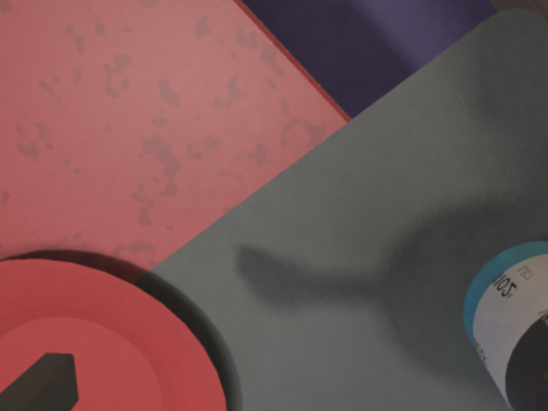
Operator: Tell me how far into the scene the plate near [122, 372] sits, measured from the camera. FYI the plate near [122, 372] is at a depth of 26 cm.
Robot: 26 cm
